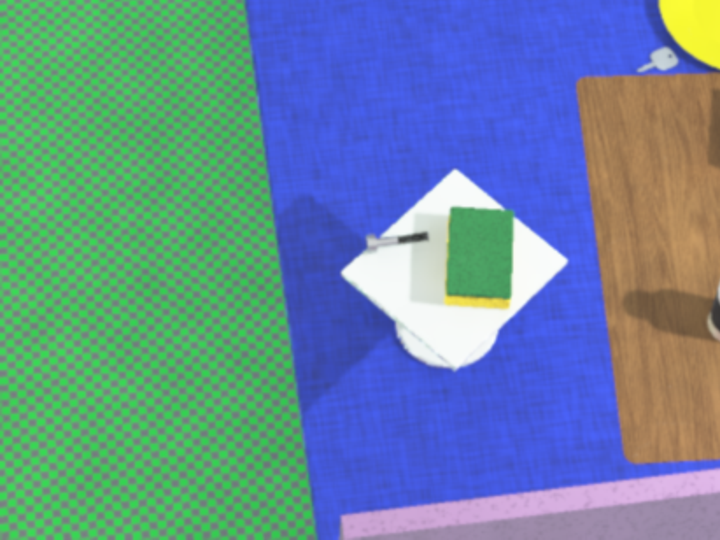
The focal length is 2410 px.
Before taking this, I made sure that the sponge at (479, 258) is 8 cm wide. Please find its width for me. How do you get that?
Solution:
Physical span: about 8.0 cm (your figure)
There's nothing to calculate: the width is 8.0 cm.
